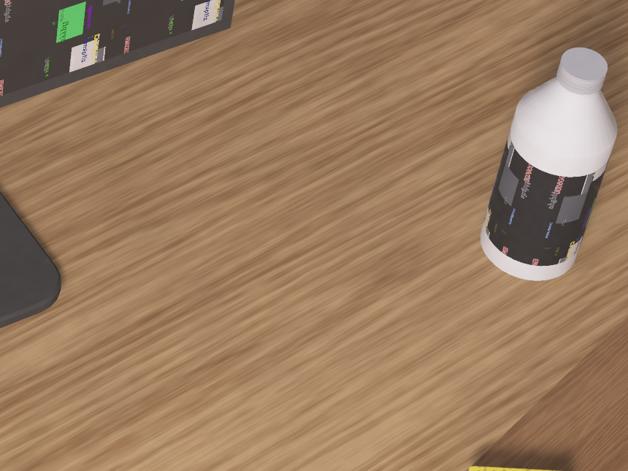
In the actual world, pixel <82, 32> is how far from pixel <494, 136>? Around 35cm.
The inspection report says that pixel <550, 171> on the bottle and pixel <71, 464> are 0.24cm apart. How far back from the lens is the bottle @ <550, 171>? Around 160cm.
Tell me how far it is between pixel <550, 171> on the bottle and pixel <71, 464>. I think there's been a mix-up: it looks like 36cm, not 0.24cm.
